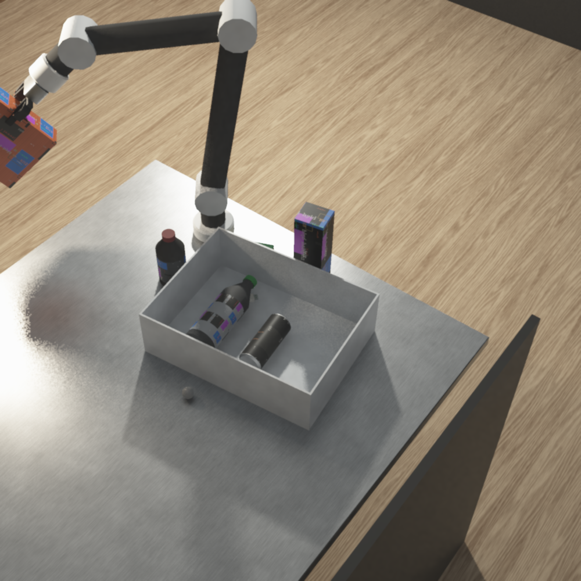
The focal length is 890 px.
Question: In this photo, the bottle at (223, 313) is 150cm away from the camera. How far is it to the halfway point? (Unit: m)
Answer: 0.75

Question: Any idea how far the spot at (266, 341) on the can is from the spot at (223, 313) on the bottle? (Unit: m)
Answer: 0.09

